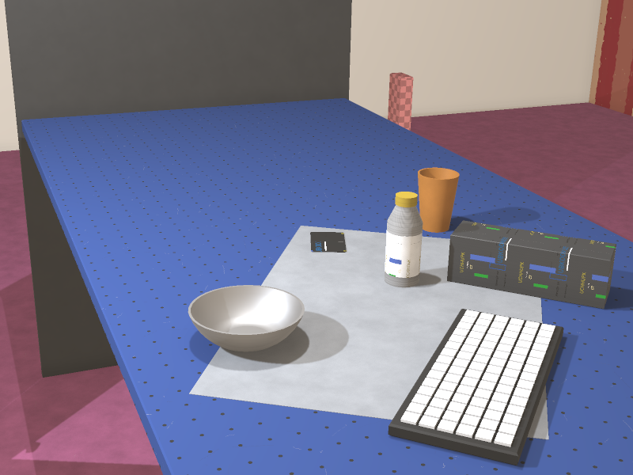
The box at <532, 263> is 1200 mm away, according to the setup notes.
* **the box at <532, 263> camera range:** 1200 mm
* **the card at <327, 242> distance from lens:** 1386 mm
